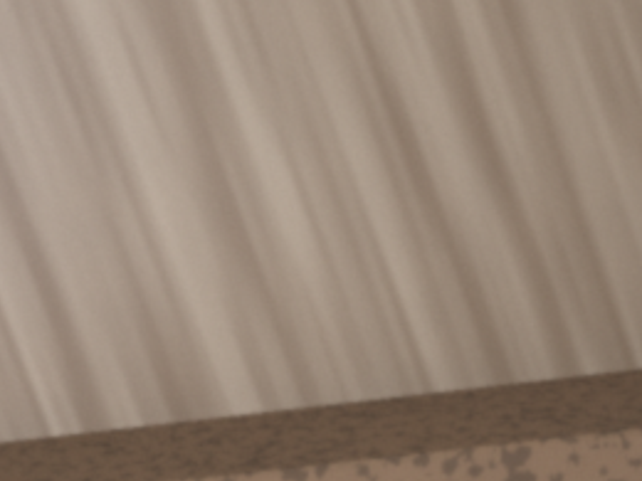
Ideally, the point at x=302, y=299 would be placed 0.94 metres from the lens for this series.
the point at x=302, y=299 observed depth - 0.2 metres
